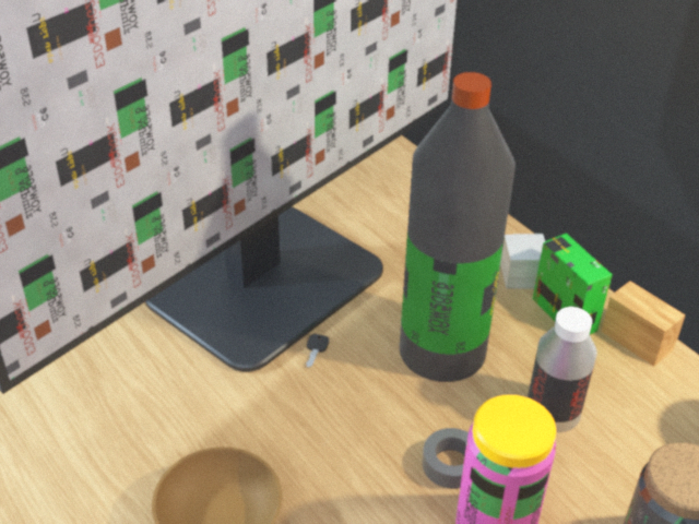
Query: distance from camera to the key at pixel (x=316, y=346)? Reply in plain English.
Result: 101.2 cm, roughly.
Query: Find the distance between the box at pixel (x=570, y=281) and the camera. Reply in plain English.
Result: 99.8 cm, roughly.
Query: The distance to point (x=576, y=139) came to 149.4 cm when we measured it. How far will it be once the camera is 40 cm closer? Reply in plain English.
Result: That would be 109.4 cm.
